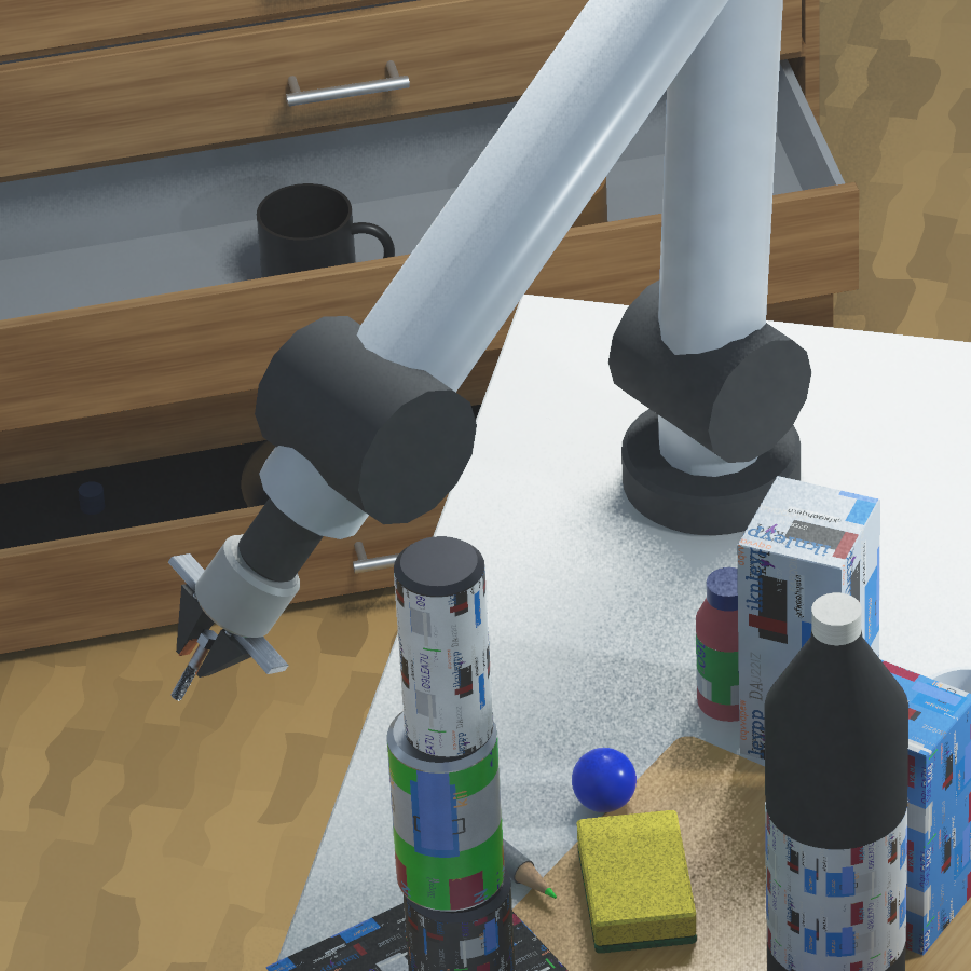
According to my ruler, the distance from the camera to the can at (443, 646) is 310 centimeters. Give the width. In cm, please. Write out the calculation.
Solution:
Distance from the camera = 310.0 cm (as stated)
Edge pixels: (399, 649), (488, 644)
Apparent size = sqrt((488 - 399)^2 + (649 - 644)^2) = 89 px
Focal length ≈ 5300 px
Real size = distance from the camera * apparent size / focal length = 310.0 * 89 / 5300 = 5.2 cm
